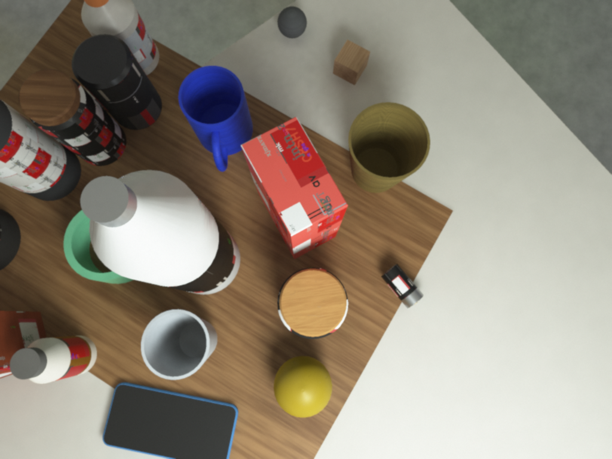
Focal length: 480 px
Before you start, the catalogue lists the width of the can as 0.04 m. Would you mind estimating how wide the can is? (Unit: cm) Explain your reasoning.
True size ≈ 4.0 cm (from the question)
No estimate is needed, so the answer is 4.0 cm.
